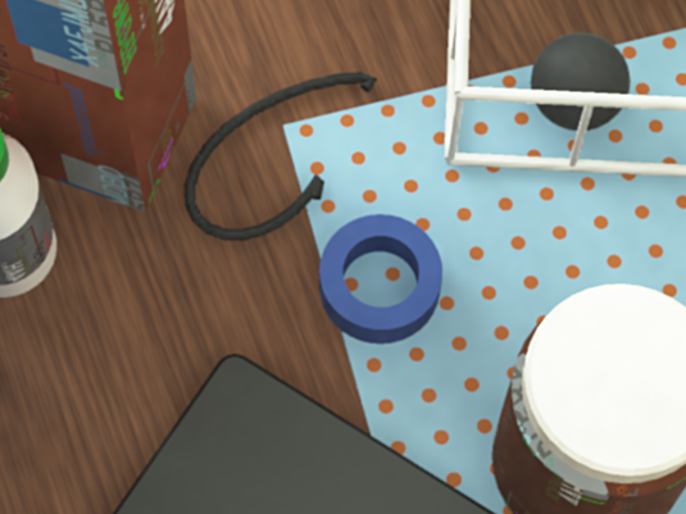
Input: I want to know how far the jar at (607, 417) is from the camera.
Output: ~746 millimetres
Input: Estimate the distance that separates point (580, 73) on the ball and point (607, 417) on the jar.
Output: ~189 millimetres
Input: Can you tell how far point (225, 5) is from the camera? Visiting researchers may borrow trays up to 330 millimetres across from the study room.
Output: ~936 millimetres
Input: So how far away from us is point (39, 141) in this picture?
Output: ~867 millimetres
